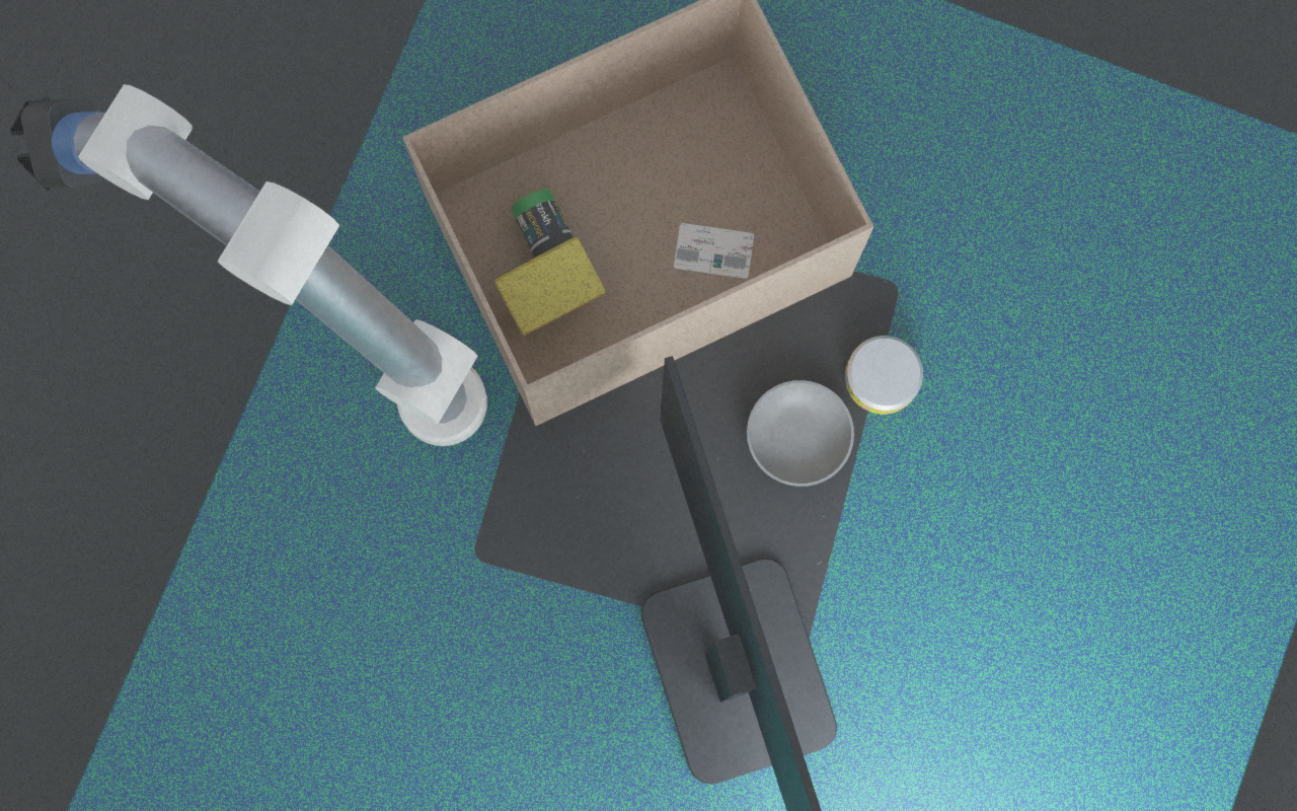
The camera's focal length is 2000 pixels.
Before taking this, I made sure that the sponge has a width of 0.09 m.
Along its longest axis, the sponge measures 0.14 m.
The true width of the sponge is 0.09 m.
